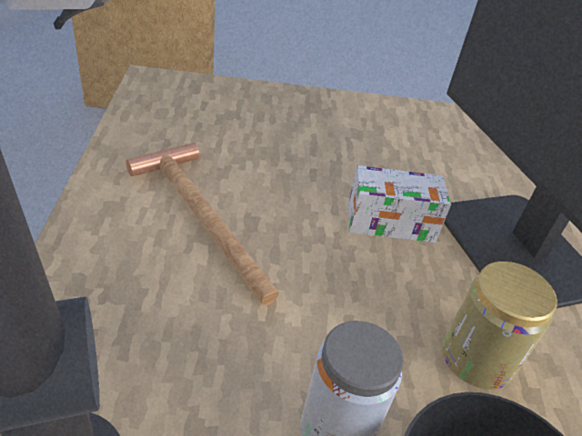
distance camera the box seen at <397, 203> 76.3 cm
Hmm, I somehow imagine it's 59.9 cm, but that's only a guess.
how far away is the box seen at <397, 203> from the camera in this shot 76.3 cm
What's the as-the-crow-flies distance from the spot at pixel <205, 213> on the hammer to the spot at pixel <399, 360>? 37.8 cm
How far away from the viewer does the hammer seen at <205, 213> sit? 76.2 cm
